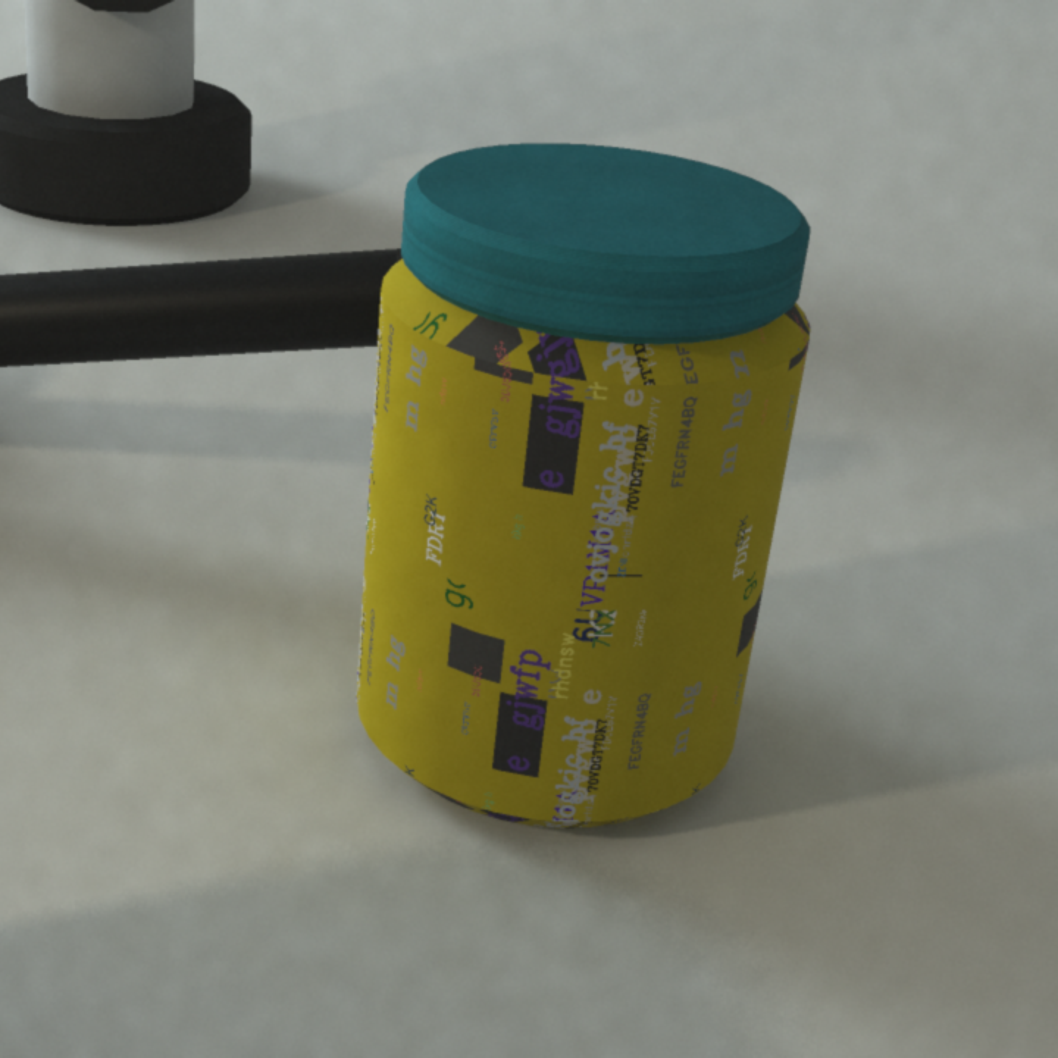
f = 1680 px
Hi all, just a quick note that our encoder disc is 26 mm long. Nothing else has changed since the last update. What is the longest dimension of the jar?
129 mm.
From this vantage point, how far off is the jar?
280 mm.
